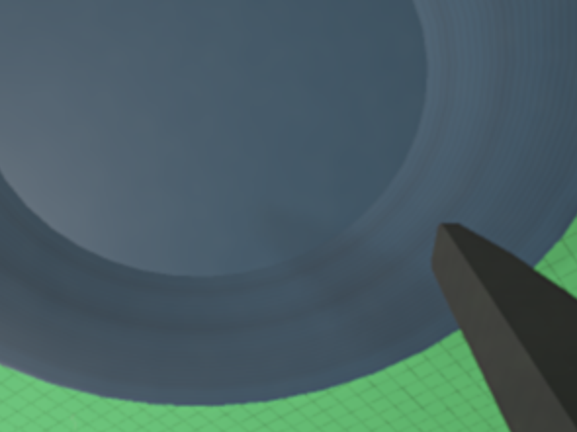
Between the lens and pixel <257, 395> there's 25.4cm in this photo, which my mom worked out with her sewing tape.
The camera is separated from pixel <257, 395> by 25.4cm.
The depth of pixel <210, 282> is 23.6cm.
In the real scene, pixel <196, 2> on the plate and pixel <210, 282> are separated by 11.3cm, point to point.
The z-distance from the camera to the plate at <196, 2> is 16.6cm.
